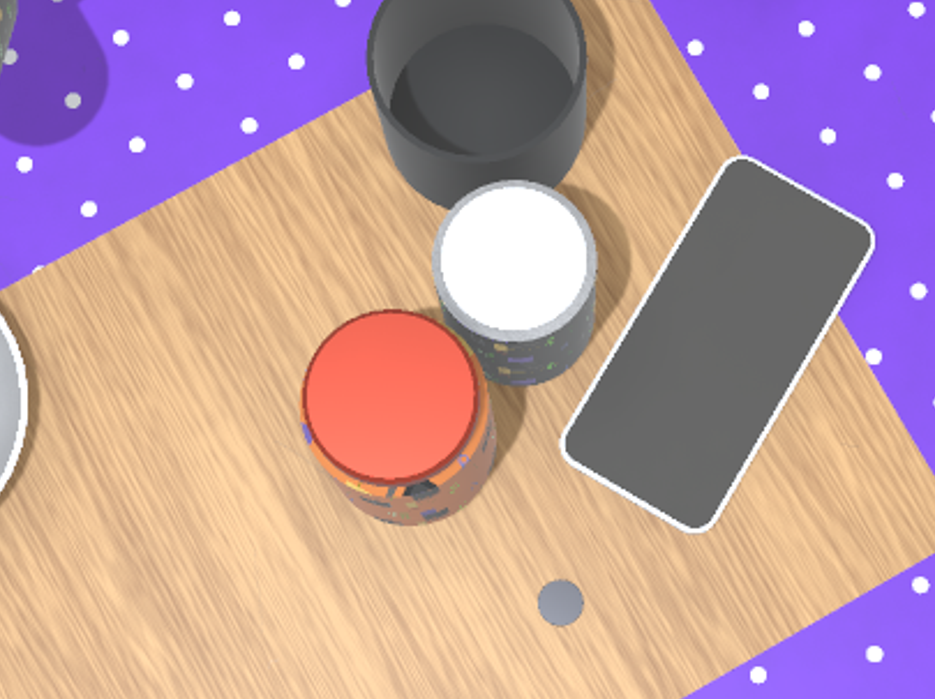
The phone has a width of 3 in.
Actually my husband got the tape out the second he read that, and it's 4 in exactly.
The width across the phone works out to 4 in.
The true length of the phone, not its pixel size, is 8 in.
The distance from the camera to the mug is 61 in.
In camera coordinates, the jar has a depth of 52 in.
